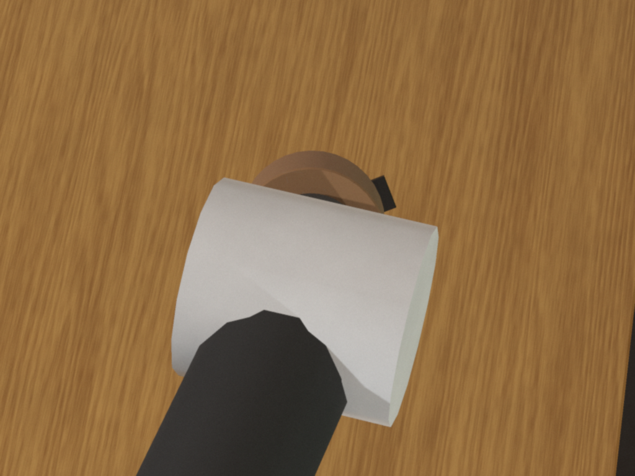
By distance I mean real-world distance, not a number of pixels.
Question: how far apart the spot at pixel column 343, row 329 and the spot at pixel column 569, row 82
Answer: 30.9in

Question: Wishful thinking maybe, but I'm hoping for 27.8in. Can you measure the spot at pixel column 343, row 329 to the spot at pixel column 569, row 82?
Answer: 30.9in

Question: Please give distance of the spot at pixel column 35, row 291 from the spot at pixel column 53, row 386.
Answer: 3.1in

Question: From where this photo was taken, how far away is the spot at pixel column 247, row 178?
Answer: 68.5in

